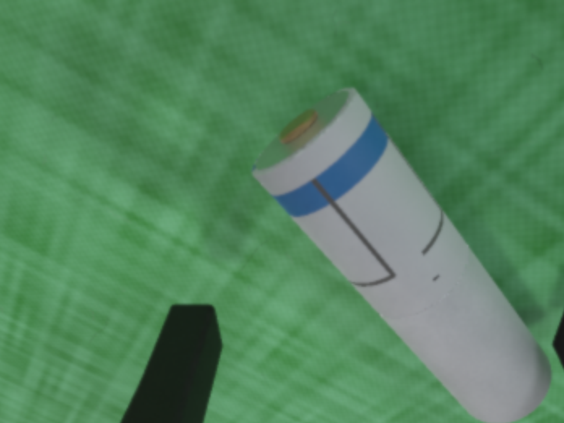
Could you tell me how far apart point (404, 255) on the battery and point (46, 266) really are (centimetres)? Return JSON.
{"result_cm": 9.8}

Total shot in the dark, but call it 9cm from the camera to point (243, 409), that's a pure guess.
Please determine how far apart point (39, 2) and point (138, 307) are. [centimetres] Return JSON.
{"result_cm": 7.5}

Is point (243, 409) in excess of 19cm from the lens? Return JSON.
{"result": false}

